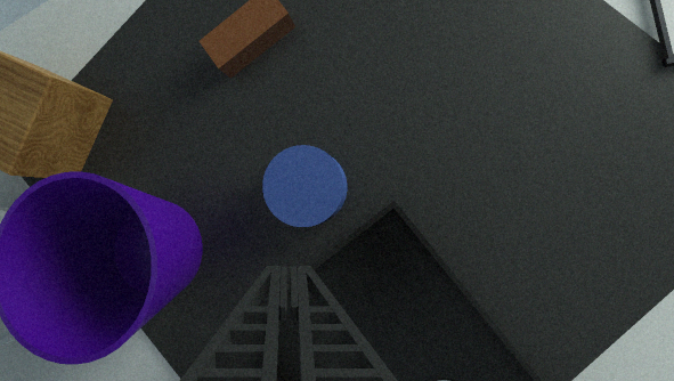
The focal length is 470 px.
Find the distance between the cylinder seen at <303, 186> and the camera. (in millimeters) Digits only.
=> 258
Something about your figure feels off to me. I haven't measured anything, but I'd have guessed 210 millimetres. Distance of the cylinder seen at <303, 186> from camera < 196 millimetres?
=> No
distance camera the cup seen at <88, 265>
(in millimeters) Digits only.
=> 268
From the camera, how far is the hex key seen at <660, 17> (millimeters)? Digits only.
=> 260
